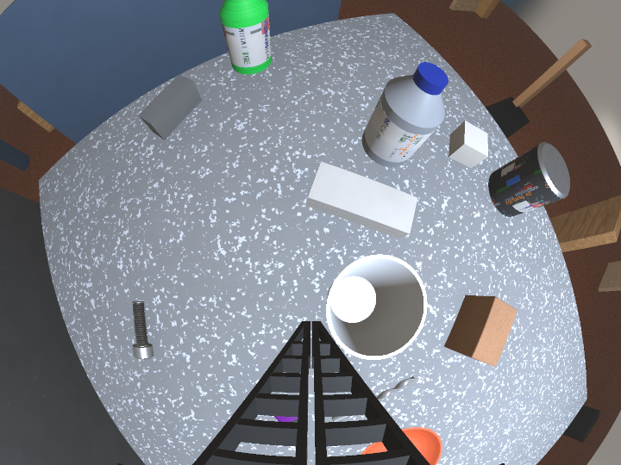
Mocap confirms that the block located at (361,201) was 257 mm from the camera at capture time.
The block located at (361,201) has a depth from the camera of 257 mm.
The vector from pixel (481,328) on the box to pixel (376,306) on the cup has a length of 122 mm.
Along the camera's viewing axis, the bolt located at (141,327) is 232 mm out.
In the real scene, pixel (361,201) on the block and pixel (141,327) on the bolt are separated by 281 mm, point to point.
